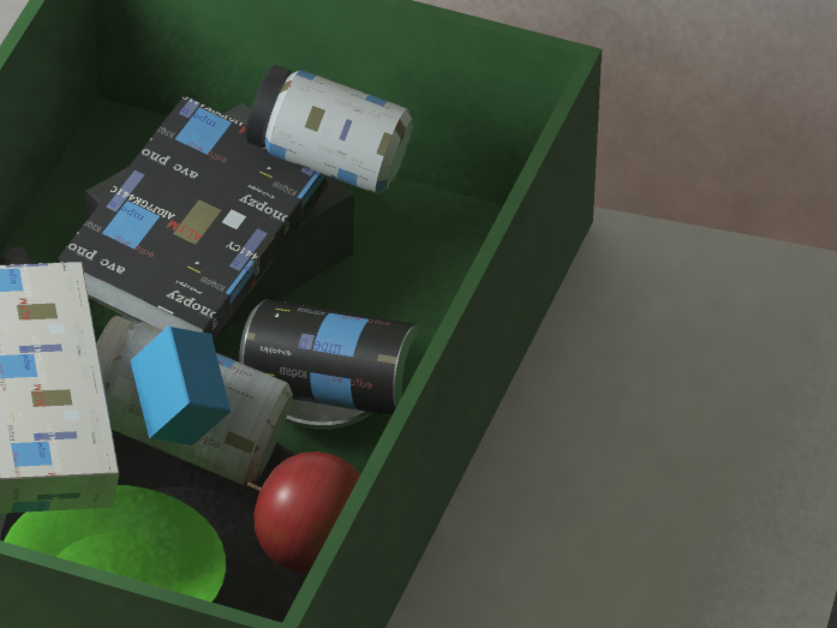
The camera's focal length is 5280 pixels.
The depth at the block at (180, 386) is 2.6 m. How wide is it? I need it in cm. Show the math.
Distance ≈ 260.0 cm (given)
Edges: (140, 396), (221, 375)
Size in pixels = √((221 − 140)² + (396 − 375)²) = 84 px
True size = distance × size in pixels / focal length = 260.0 × 84 / 5280 = 4.1 cm
